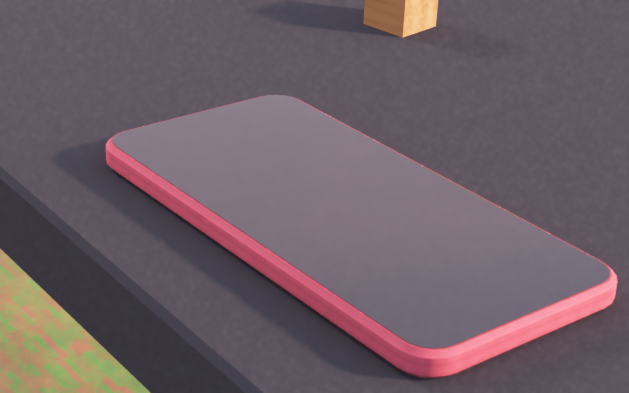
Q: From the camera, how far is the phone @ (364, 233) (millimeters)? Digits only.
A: 380
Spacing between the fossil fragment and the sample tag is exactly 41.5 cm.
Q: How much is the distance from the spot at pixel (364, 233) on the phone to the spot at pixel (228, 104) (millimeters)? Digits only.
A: 115
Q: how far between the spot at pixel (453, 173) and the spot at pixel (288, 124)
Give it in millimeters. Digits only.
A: 55
